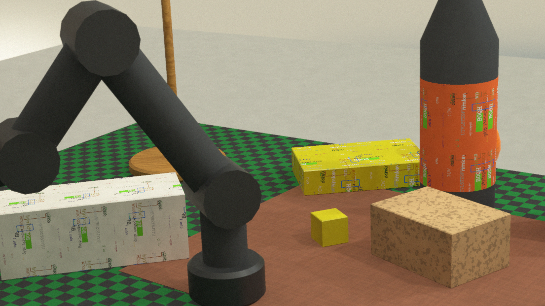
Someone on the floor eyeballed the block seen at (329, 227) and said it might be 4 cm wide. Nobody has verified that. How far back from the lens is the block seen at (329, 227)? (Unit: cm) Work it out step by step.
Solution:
Physical size ≈ 3.7 cm
Endpoints: (311, 230), (347, 224)
Size in the image = √((347 − 311)² + (230 − 224)²) = 36 px
Focal length ≈ 1030 px
Depth = focal length × physical size / size in the image = 1030 × 3.7 / 36 = 105.9 cm
